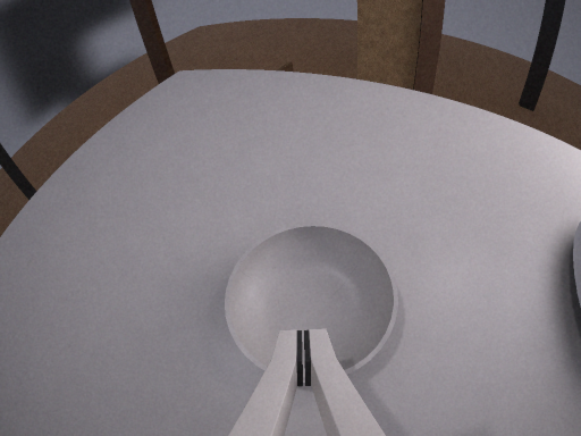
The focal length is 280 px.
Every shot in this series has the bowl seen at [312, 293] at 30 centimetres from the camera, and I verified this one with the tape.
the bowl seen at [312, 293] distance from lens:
30 centimetres
